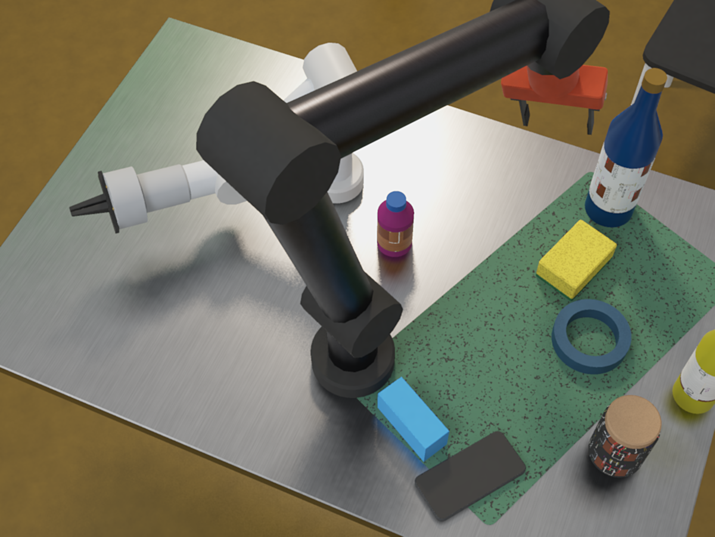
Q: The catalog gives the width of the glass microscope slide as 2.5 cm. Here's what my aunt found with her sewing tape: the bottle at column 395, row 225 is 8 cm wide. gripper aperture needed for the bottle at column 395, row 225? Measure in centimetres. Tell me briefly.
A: The stated value is 8 cm.
